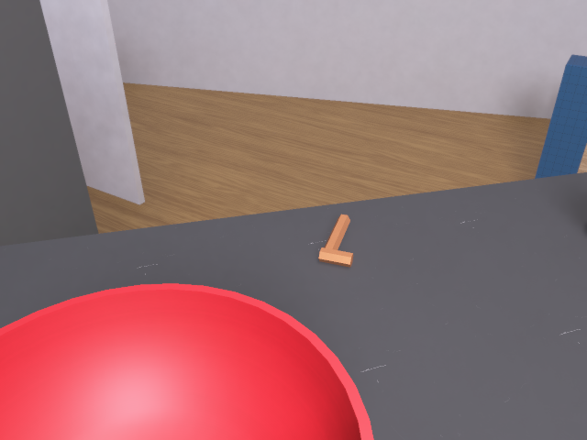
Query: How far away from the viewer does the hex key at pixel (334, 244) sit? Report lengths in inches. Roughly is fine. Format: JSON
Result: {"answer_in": 11}
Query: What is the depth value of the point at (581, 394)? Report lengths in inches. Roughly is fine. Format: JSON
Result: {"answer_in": 8}
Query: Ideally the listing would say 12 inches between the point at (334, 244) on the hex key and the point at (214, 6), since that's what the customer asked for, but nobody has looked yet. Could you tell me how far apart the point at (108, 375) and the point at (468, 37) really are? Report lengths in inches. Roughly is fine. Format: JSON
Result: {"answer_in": 144}
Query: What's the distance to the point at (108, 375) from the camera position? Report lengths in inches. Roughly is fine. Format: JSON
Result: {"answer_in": 7}
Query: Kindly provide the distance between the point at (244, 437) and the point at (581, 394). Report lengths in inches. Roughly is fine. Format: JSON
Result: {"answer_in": 5}
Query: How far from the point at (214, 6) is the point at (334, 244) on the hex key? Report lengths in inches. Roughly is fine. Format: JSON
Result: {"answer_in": 150}
